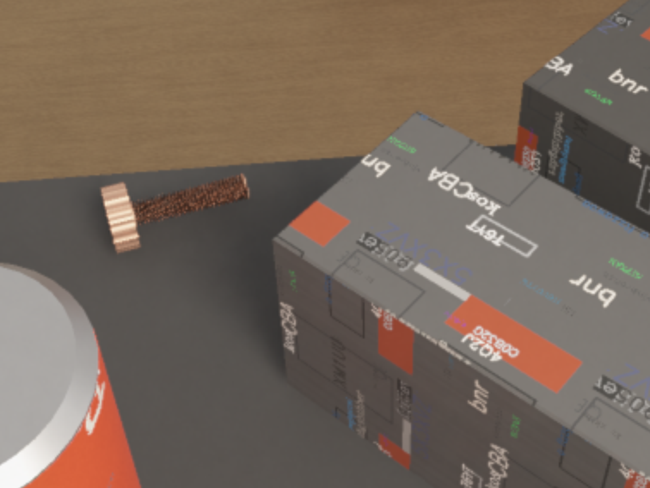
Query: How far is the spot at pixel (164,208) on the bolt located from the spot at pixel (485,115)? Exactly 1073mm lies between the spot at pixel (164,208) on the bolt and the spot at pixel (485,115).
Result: 1073mm
